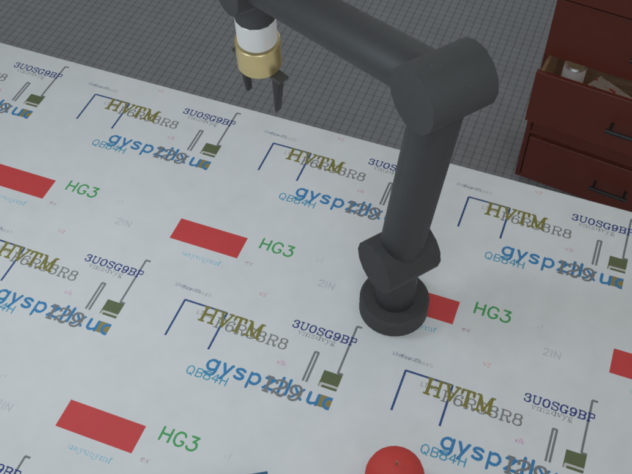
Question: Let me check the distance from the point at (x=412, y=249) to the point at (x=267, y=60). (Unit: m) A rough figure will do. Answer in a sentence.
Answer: Measured in 3D, the distance from the point at (x=412, y=249) to the point at (x=267, y=60) is 0.38 m.

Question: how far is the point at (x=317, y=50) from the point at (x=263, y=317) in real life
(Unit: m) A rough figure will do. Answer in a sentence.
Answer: As the crow flies, the point at (x=263, y=317) to the point at (x=317, y=50) is 1.66 m.

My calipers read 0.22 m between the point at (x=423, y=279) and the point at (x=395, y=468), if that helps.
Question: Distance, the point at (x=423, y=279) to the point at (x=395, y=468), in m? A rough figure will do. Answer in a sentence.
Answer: The direct distance between the point at (x=423, y=279) and the point at (x=395, y=468) works out to 0.22 m.

